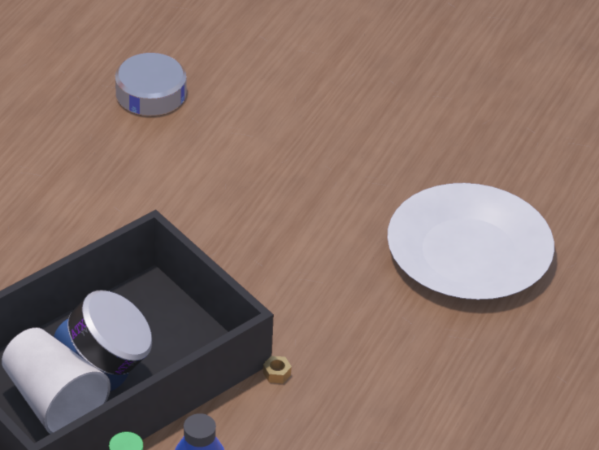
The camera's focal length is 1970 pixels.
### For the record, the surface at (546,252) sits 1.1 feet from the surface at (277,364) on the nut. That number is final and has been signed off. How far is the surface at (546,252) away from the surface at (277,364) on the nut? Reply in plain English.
That's given as 1.1 feet.

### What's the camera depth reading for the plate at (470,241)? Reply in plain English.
Depth: 7.2 feet.

